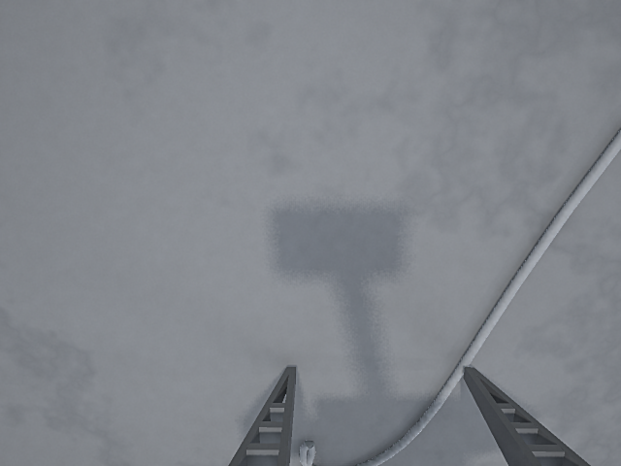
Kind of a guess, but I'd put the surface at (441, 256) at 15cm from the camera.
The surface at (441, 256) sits 17cm from the camera.
